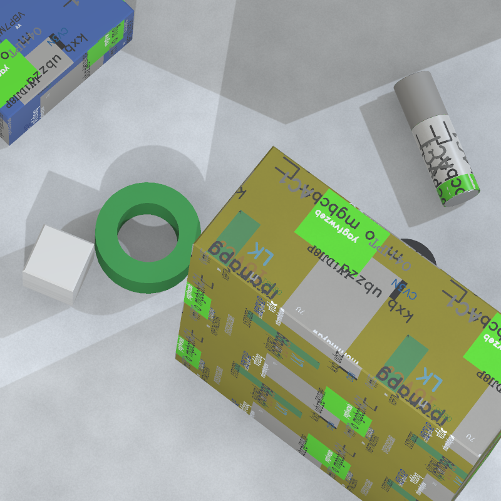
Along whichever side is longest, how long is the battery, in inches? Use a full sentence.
The true length of the battery, not its pixel size, is 2.8 inches.
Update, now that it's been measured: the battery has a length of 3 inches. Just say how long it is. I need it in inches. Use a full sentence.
The span of the battery along its longest direction is 3 inches.
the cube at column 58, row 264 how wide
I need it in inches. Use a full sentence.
The span of the cube at column 58, row 264 from edge to edge is 1.3 inches.
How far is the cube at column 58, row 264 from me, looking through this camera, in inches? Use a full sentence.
Relative to the camera, the cube at column 58, row 264 sits at a depth of 56.6 inches.
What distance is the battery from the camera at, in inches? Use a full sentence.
The depth of the battery is 57.9 inches.
